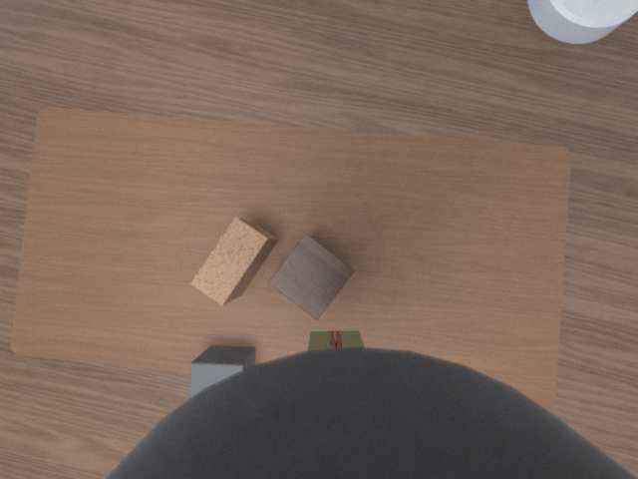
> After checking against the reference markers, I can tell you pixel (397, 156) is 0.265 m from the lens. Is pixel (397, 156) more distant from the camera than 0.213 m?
Yes.
